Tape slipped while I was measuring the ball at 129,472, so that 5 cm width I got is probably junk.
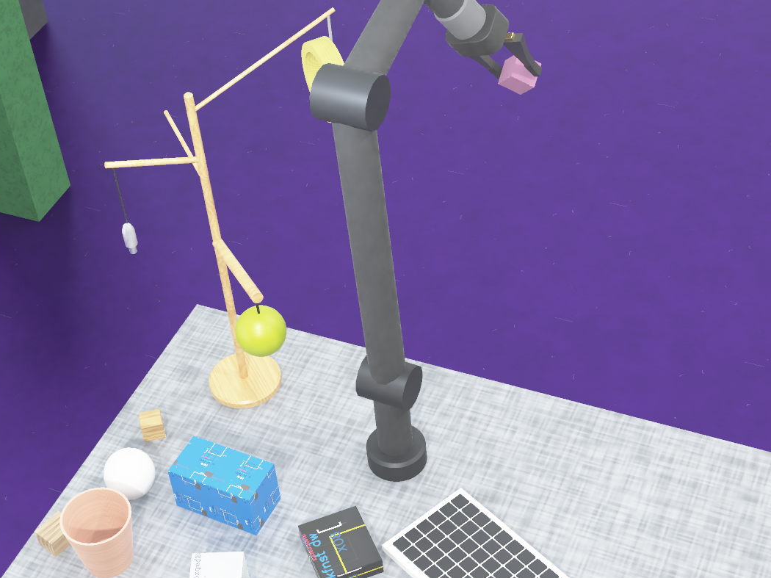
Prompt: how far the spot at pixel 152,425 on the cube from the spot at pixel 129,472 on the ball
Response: around 11 cm

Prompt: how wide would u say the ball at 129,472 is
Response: around 6 cm

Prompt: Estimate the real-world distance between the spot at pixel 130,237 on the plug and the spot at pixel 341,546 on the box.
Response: around 45 cm

